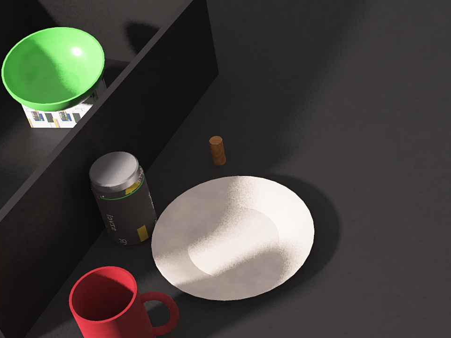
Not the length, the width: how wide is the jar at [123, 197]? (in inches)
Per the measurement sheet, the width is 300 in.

That 300 in doesn't fit this picture. I'd estimate 2.7 in.

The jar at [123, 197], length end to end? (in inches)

5.2 in

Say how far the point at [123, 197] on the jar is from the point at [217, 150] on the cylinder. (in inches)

7.7 in

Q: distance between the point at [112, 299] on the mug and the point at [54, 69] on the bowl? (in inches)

18.4 in

